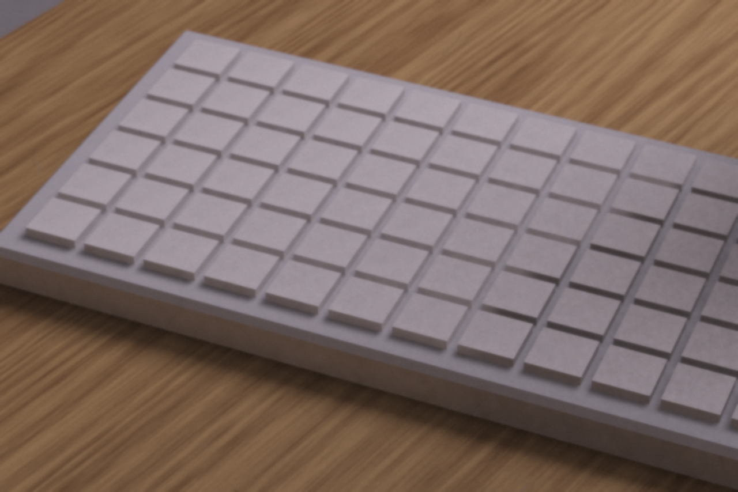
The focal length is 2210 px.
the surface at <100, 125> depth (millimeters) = 683
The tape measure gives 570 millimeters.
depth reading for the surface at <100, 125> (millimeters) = 570
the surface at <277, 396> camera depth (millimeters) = 504
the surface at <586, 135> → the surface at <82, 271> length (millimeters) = 134
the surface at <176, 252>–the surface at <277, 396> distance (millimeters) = 46
